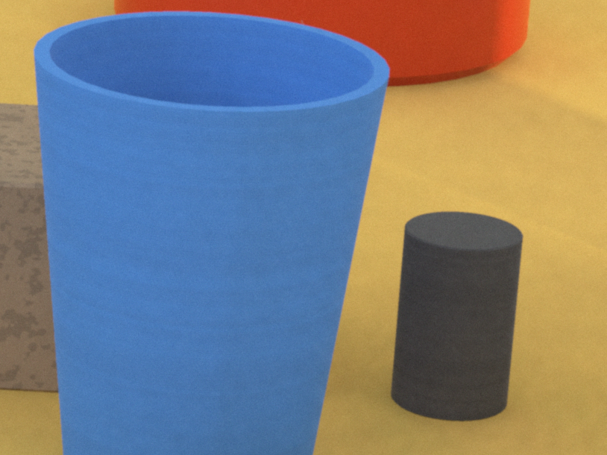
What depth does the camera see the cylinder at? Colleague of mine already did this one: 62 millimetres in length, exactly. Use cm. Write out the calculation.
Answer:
True size ≈ 6.2 cm, as given
Edges: (448, 420), (465, 212)
Apparent size = √((465 − 448)² + (420 − 212)²) = 209 px
Focal length ≈ 3400 px
Distance from the camera = focal length × true size / apparent size = 3400 × 6.2 / 209 = 100.9 cm
